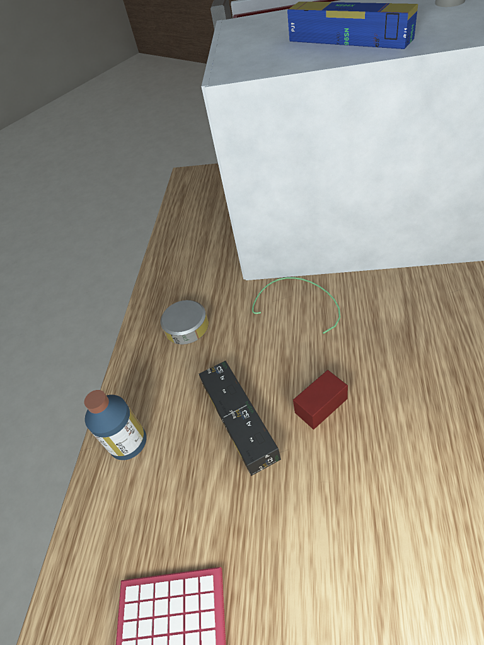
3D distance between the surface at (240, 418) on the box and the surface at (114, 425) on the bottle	180 mm.
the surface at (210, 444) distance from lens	701 mm.
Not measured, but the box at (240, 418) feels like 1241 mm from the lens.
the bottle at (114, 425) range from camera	640 mm.
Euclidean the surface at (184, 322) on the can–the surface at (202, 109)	2851 mm.
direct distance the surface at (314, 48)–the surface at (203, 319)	458 mm.
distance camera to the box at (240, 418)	678 mm.
